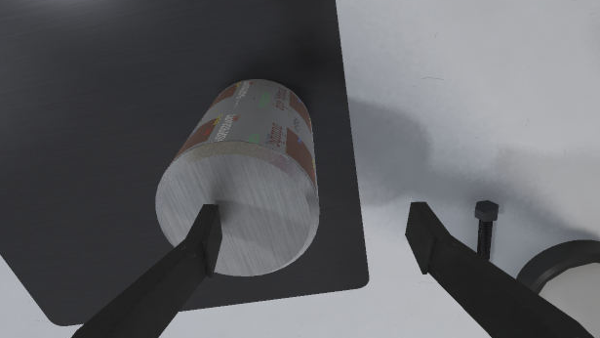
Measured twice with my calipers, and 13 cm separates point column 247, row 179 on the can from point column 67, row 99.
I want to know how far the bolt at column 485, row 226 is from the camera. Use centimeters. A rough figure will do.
21 cm.

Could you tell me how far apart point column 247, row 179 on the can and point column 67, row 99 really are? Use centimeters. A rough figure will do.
The answer is 13 cm.

